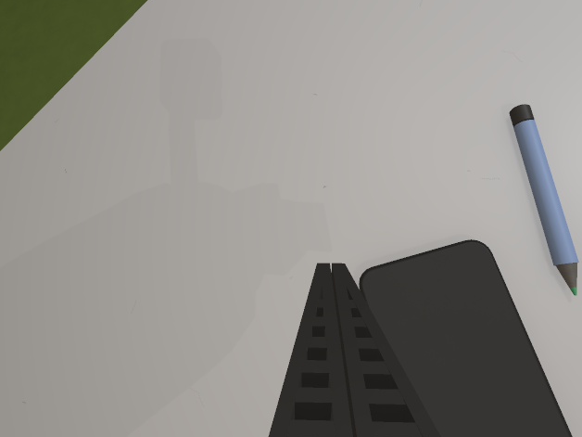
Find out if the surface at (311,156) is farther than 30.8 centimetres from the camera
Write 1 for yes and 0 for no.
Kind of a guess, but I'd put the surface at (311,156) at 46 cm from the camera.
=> 0.
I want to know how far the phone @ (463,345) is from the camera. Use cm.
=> 17 centimetres.
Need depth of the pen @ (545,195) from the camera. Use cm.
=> 17.7 centimetres.
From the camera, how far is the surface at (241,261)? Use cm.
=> 21.2 centimetres.
